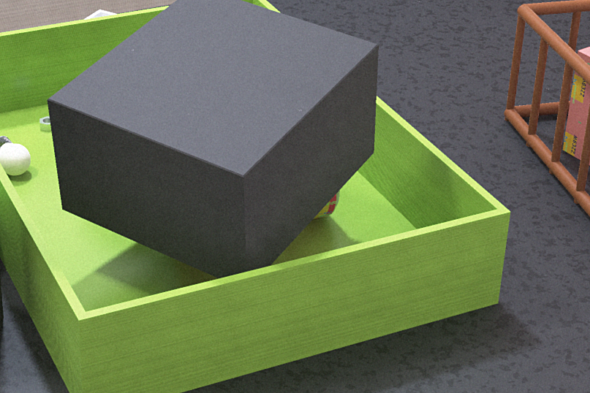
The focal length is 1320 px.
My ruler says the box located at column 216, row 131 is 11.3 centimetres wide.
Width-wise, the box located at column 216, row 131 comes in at 11.3 centimetres.
